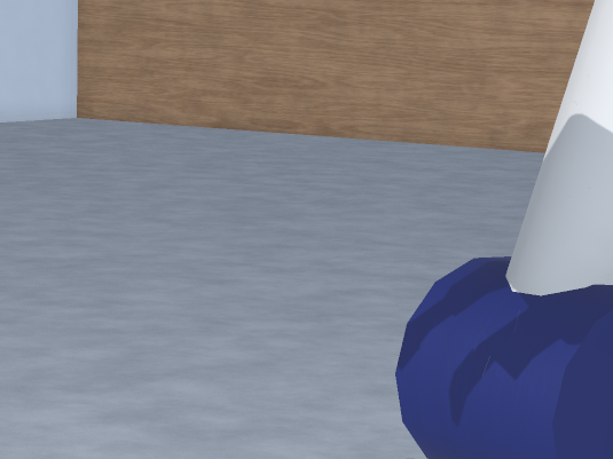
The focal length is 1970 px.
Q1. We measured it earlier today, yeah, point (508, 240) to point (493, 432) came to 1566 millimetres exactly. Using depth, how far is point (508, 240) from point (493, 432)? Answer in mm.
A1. 1566 millimetres

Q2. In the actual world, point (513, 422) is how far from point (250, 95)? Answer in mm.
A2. 3240 millimetres

